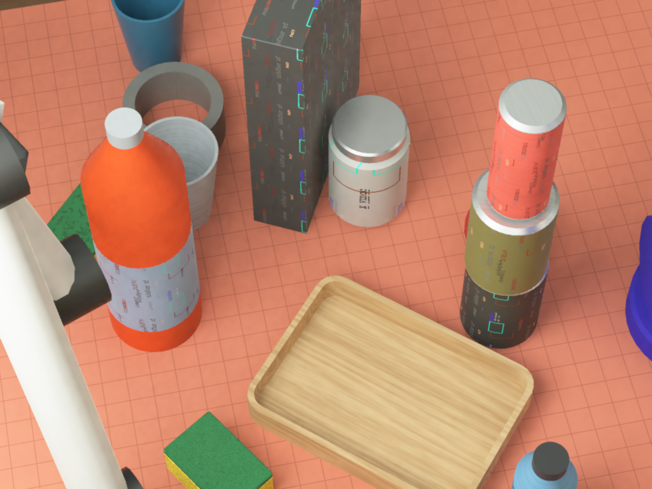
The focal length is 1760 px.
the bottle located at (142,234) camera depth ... 1.5 m
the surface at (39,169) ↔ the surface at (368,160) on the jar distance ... 0.4 m
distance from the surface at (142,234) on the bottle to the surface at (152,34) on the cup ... 0.3 m
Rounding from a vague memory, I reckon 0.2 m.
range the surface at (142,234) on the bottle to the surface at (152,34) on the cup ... 0.3 m
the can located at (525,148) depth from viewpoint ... 1.4 m
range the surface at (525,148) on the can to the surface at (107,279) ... 0.4 m
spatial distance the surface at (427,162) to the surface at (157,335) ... 0.3 m
